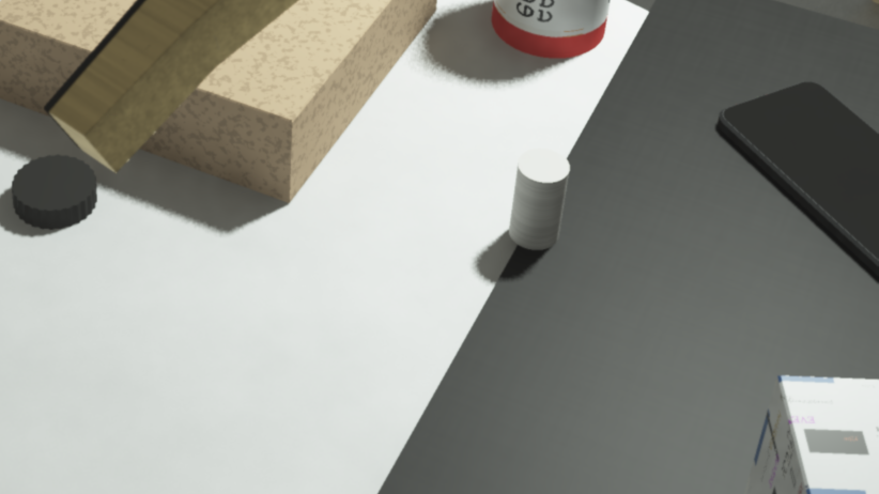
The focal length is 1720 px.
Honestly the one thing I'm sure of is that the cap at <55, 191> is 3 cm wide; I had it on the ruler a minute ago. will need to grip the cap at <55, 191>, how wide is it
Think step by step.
Physical span ≈ 3.0 cm (from the question)
No estimate is needed, so the answer is 3.0 cm.
